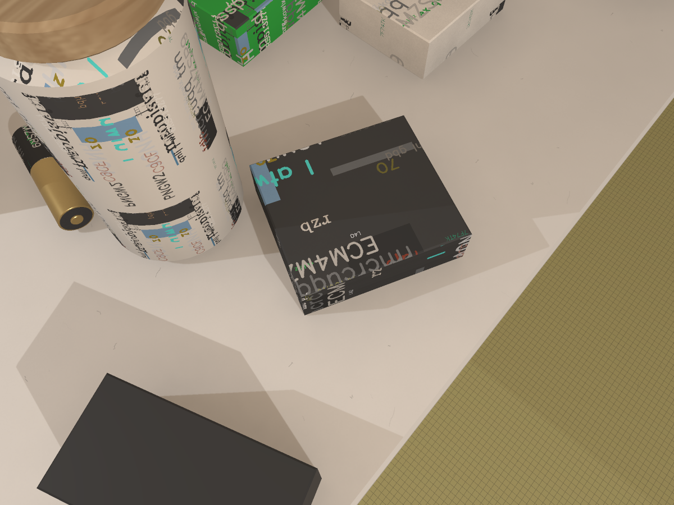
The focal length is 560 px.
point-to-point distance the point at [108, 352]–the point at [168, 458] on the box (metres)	0.084
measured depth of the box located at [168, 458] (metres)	0.203
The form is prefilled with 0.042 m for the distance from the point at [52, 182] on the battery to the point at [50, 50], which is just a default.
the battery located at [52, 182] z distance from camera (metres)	0.289
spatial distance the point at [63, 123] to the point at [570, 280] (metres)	0.98
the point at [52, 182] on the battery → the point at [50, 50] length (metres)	0.144
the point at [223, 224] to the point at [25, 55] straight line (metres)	0.128
